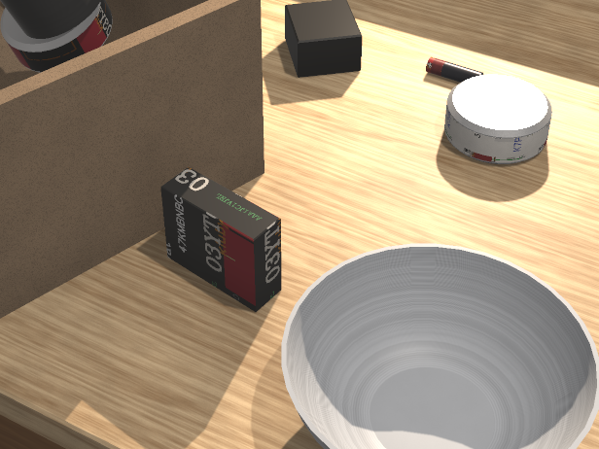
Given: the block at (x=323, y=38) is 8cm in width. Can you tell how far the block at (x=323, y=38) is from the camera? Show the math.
Actual size ≈ 8.0 cm (from the question)
Opposite edges: (286, 41), (361, 34)
Size in pixels = √((361 − 286)² + (41 − 34)²) = 75 px
Focal length ≈ 1090 px
Depth = focal length × actual size / size in pixels = 1090 × 8.0 / 75 = 116.3 cm
